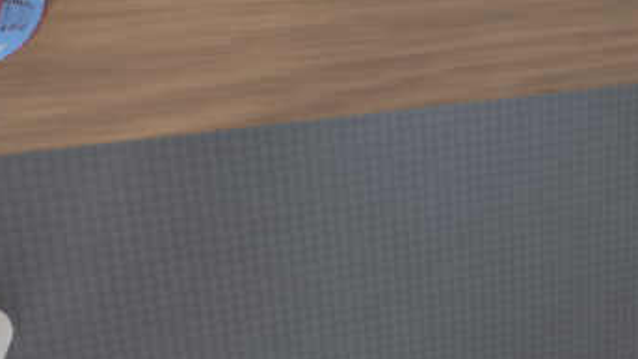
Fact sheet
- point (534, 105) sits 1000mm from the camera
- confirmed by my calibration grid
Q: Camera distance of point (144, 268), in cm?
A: ~90.6 centimeters
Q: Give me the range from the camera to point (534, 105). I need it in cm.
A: 100 centimeters
